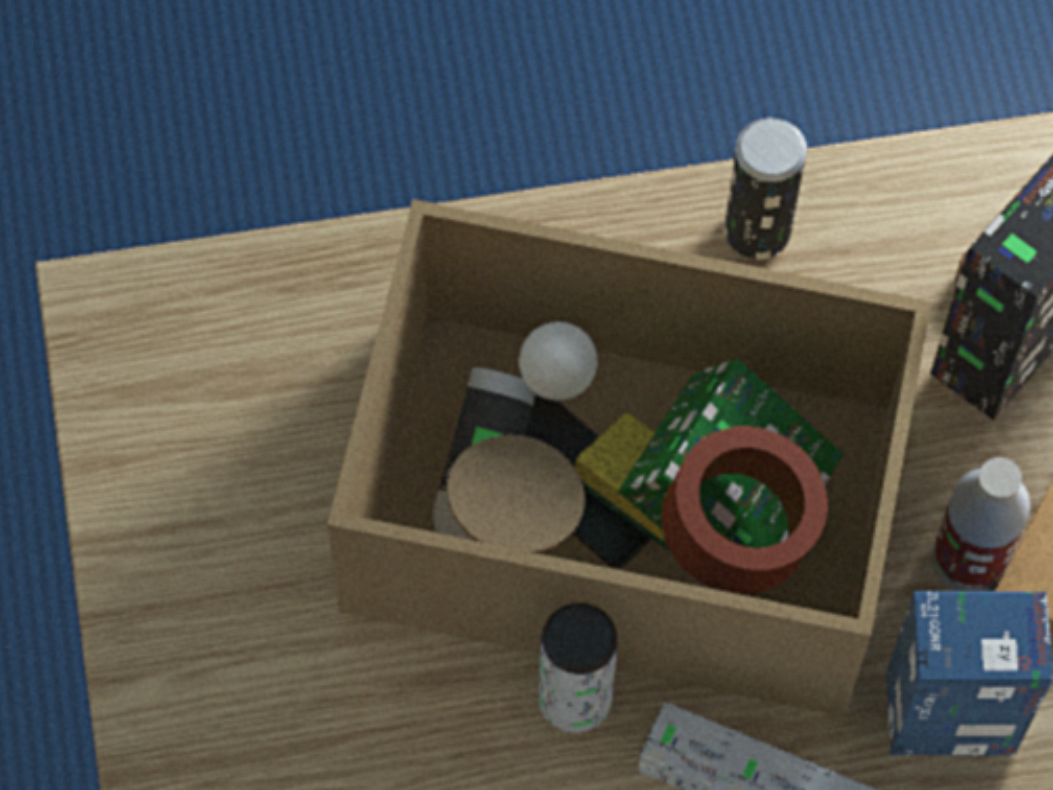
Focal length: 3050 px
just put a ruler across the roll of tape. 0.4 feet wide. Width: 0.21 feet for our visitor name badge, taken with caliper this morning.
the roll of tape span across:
0.4 feet.
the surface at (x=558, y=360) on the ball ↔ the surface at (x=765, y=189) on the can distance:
0.8 feet.
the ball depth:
8.3 feet.
